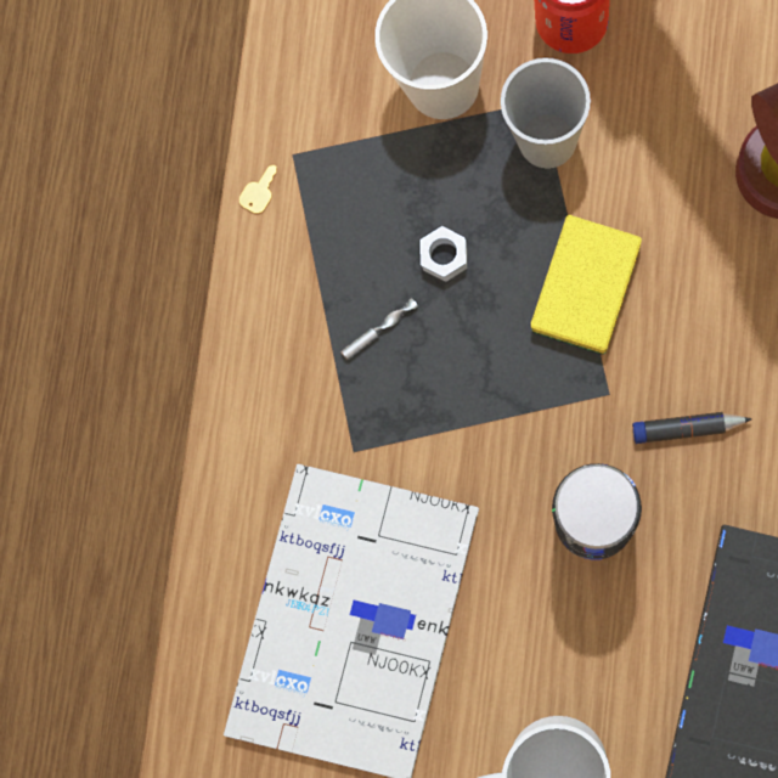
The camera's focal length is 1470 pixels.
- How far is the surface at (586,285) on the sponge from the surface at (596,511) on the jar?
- About 0.241 m
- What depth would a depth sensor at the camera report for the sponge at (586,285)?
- About 1.268 m
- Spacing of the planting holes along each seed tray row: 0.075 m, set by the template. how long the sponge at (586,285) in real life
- About 0.108 m
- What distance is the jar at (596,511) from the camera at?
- About 1.111 m
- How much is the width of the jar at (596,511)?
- About 0.067 m
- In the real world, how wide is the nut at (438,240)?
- About 0.039 m
